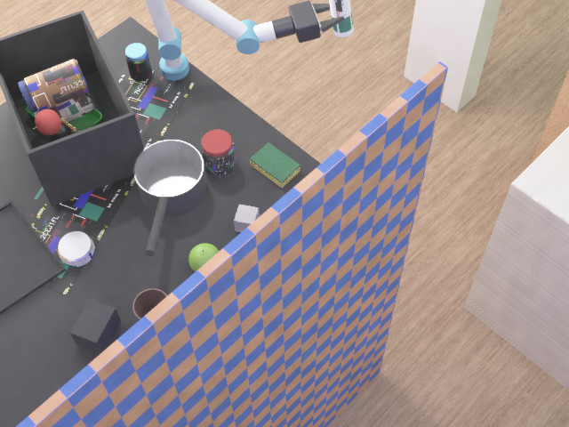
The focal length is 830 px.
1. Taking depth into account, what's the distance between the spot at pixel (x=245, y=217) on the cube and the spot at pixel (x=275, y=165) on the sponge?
0.18 m
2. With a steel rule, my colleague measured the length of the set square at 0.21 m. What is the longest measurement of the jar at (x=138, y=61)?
0.1 m
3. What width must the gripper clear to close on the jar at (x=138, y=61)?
0.06 m
